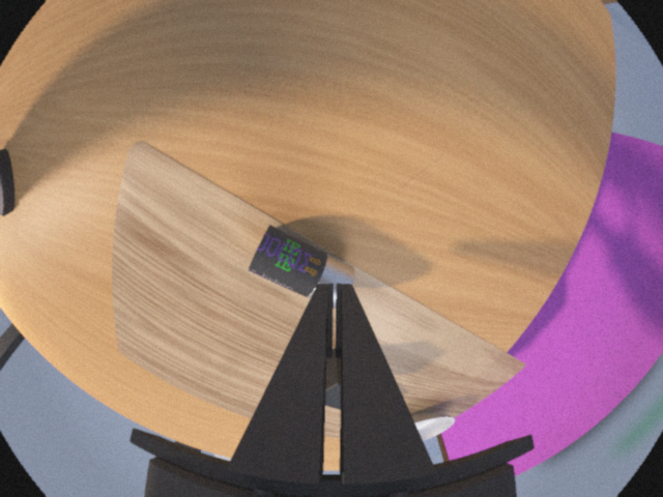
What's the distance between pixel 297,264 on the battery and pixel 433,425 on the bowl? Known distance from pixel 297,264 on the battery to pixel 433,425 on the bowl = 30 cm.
30 cm
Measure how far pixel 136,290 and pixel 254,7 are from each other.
18.5 cm
